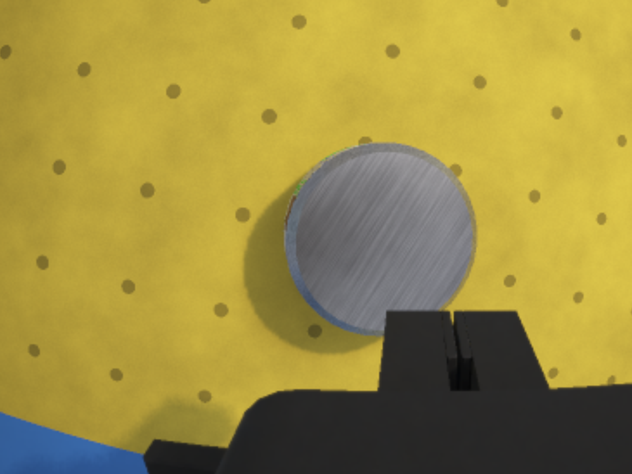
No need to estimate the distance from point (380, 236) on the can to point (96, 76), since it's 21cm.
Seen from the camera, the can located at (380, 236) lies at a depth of 29.7cm.
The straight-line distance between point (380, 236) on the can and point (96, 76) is 21cm.
